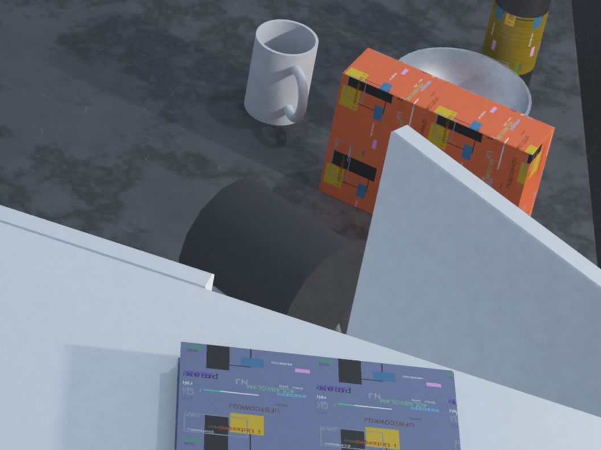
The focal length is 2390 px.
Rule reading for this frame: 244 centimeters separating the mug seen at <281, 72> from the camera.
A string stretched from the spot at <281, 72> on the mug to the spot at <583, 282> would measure 111 centimeters.
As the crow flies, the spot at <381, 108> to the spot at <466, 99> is 8 centimeters.
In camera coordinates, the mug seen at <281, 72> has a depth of 244 centimeters.
